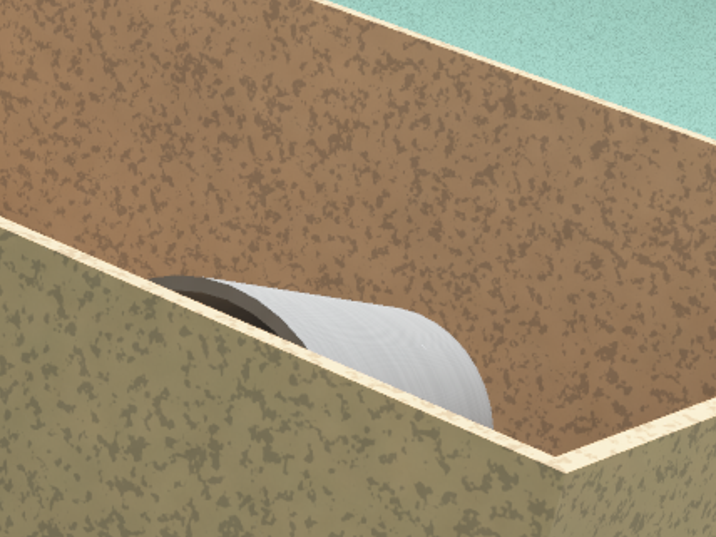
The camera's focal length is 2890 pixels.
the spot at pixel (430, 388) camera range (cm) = 59.8
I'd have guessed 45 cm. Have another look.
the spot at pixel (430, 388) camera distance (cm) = 59.8
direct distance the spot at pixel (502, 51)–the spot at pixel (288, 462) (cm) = 137
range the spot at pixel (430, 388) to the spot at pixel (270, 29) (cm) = 24.3
